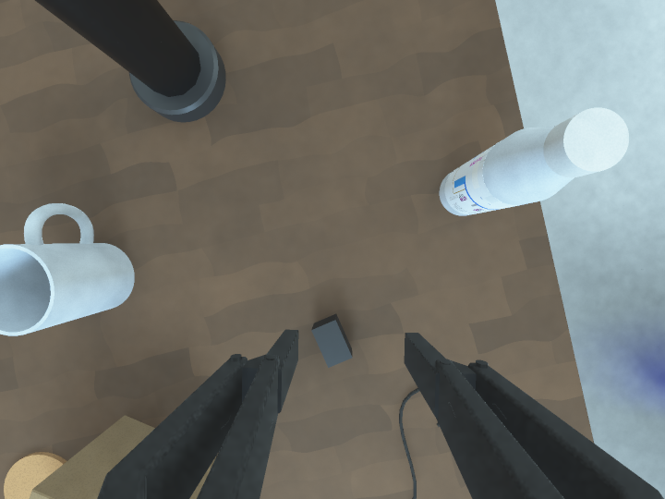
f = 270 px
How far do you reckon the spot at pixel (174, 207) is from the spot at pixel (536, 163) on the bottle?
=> 312 mm
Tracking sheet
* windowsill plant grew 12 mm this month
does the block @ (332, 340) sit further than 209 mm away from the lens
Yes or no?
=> Yes
